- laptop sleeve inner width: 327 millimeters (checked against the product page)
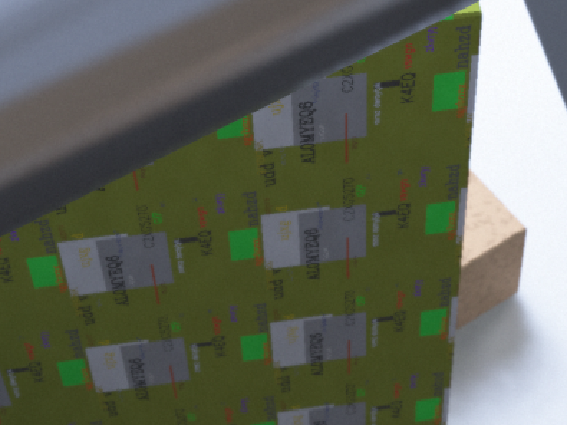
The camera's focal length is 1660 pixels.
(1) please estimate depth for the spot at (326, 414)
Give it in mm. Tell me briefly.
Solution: Depth: 562 millimeters.
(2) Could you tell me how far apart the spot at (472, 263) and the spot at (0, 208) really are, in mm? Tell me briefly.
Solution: Close to 370 millimeters.
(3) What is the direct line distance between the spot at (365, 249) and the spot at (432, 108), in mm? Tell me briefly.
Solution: Roughly 64 millimeters in a straight line.
